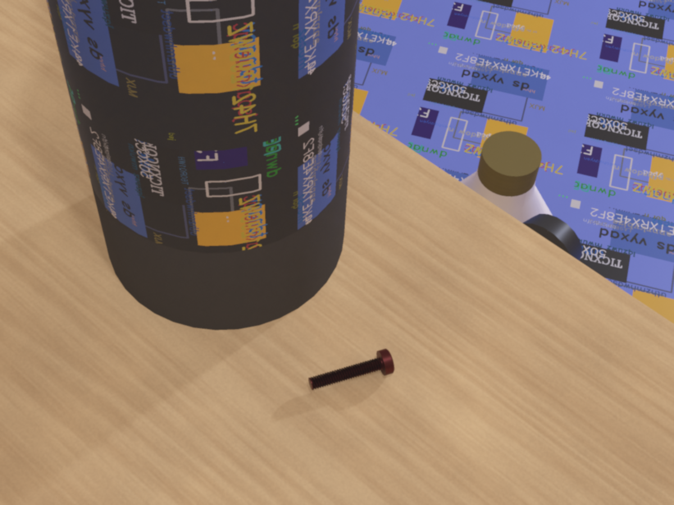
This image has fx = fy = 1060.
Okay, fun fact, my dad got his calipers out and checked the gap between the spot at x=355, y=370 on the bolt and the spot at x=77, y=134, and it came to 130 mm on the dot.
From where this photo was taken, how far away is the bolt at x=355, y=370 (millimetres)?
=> 301 mm.
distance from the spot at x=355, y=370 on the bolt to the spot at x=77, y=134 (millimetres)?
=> 130 mm.
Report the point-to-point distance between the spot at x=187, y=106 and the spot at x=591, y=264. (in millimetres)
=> 669 mm.
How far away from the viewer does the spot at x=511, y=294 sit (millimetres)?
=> 325 mm.
